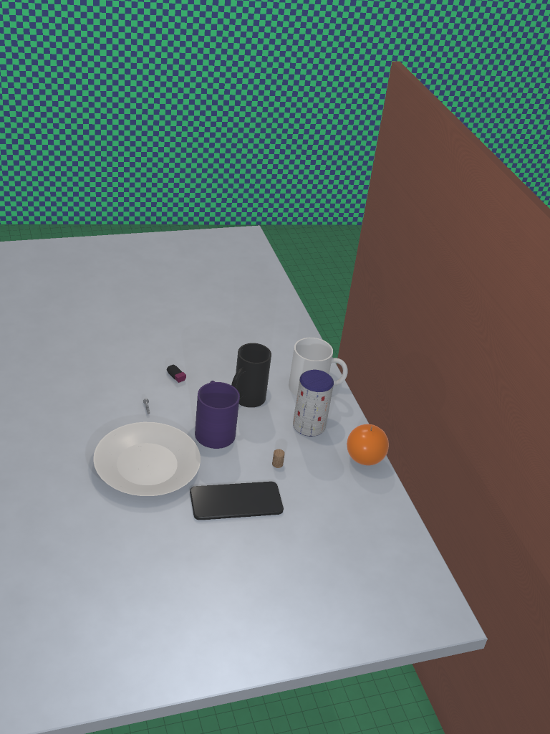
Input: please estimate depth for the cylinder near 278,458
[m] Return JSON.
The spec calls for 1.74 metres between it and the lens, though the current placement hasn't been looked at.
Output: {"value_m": 1.77}
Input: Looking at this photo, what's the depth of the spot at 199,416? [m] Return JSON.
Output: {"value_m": 1.78}
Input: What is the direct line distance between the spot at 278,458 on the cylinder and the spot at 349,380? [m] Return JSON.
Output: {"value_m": 1.07}
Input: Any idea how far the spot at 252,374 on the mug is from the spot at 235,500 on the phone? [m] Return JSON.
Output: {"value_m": 0.28}
